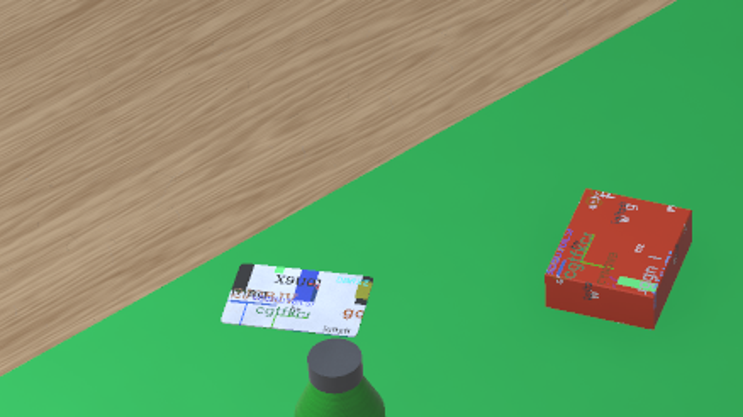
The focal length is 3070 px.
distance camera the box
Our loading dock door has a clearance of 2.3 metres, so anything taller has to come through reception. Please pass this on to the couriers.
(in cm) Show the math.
Real size ~ 7.4 cm
Edge pixels: (560, 245), (677, 271)
Size in pixels = sqrt((677 - 560)**2 + (271 - 245)**2) = 120 px
Depth = focal length * real size / size in pixels = 3070 * 7.4 / 120 = 189.3 cm
